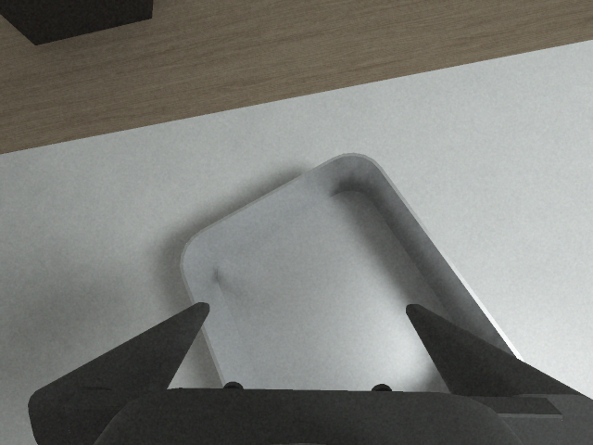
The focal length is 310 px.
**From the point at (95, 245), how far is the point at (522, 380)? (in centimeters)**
about 45.4 centimeters

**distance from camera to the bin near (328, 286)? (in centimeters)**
about 33.7 centimeters

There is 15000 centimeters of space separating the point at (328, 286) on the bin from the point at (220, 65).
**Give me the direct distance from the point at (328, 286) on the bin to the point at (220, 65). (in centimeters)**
Roughly 139.8 centimeters. The 15000 centimeters figure must have the wrong number or unit.

